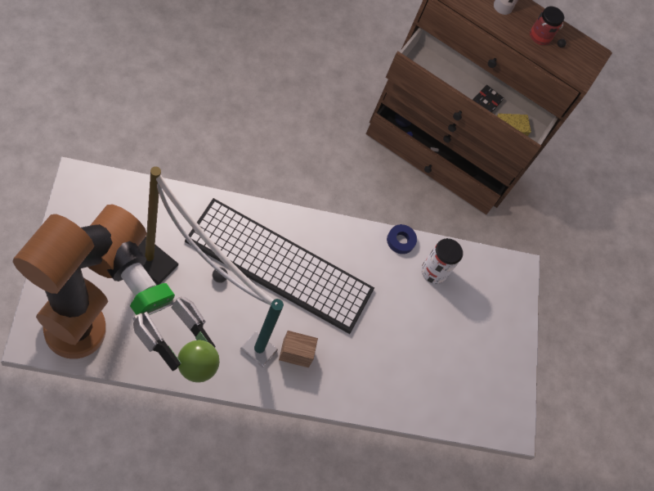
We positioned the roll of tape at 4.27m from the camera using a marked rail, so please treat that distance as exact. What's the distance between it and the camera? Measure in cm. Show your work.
Distance from the camera = 427.0 cm (as stated)
There's nothing to calculate: the depth is 427.0 cm.
